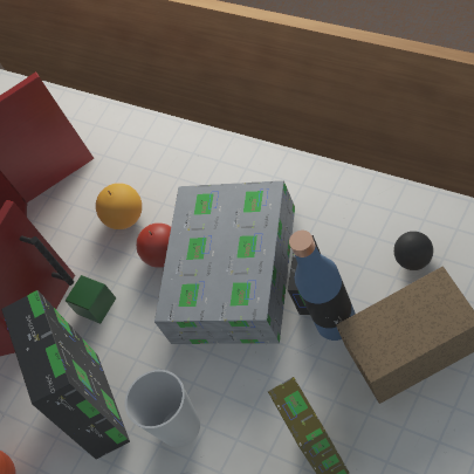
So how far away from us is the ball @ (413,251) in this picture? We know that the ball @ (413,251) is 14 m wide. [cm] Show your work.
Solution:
14 m can't be right, so I'll go by the picture.
True size ~ 5.4 cm
Edge pixels: (399, 264), (427, 236)
Apparent size = sqrt((427 - 399)**2 + (264 - 236)**2) = 40 px
Focal length ~ 1040 px
Distance from the camera = focal length * true size / apparent size = 1040 * 5.4 / 40 = 140.4 cm
